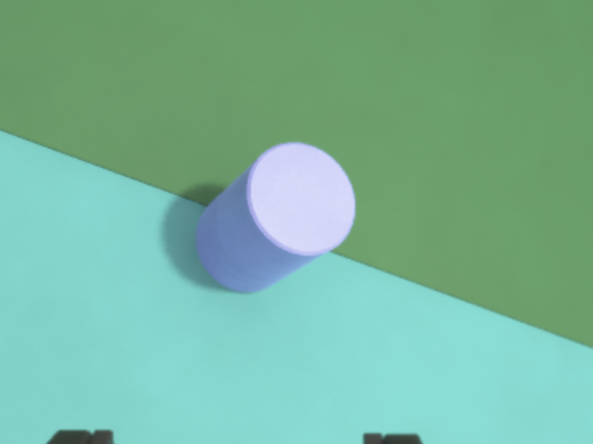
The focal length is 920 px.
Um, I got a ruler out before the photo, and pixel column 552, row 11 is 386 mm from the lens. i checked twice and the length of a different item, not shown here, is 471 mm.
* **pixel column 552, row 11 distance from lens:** 386 mm.
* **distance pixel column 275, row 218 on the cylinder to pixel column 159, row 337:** 58 mm.
